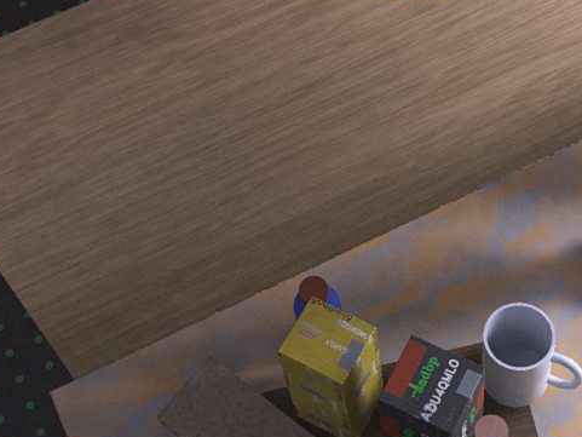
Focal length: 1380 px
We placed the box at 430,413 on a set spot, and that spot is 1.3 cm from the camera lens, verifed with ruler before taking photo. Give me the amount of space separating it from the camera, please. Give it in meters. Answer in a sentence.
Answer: That 1.3 cm doesn't fit this picture. I'd estimate 1.3 meters.
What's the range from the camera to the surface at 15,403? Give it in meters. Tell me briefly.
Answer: Looks like 2.5 meters.
